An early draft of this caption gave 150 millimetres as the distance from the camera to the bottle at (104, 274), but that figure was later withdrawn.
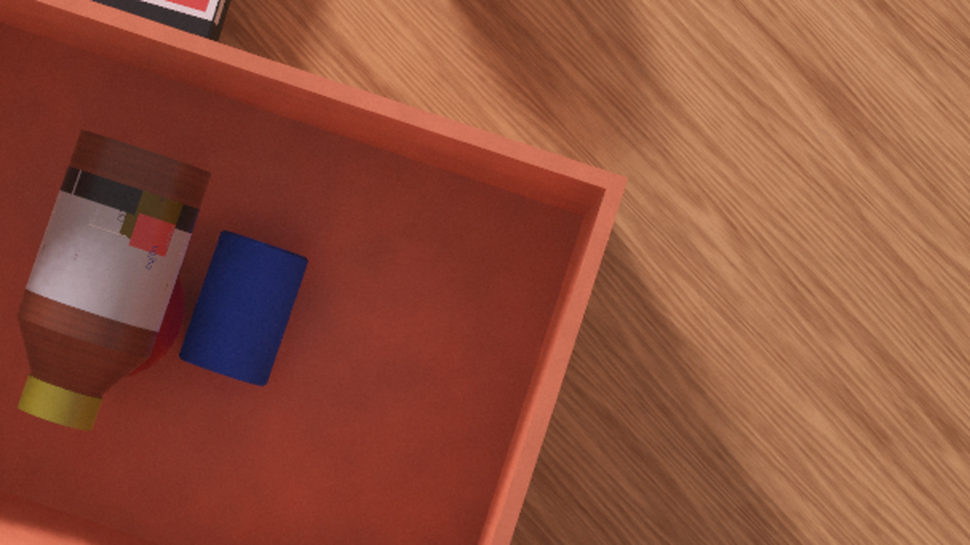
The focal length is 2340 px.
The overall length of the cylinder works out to 55 millimetres.
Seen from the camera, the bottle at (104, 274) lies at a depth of 881 millimetres.
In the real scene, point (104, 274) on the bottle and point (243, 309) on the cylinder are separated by 92 millimetres, point to point.
